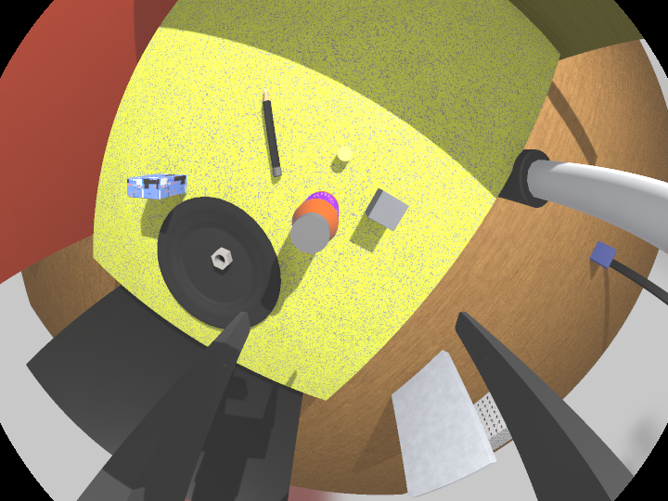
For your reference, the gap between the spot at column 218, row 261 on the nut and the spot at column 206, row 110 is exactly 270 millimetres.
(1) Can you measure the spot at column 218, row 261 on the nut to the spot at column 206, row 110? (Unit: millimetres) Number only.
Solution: 270
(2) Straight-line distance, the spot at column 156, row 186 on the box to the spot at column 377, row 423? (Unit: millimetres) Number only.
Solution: 2713
